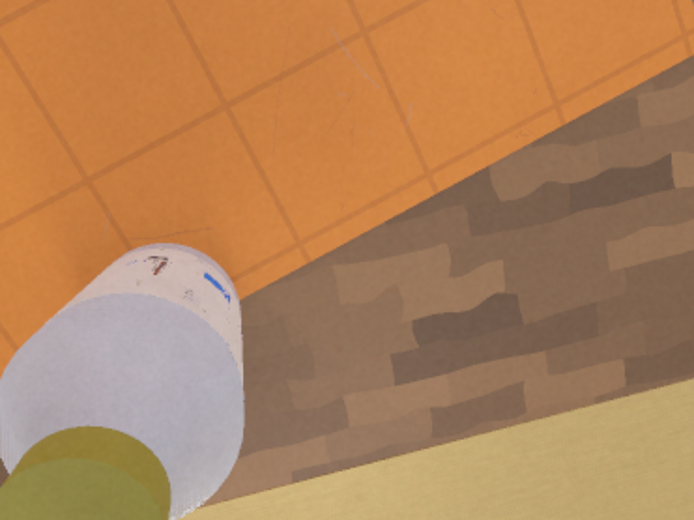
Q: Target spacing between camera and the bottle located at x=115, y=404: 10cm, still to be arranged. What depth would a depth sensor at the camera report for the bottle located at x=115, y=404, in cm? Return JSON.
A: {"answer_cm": 12.4}
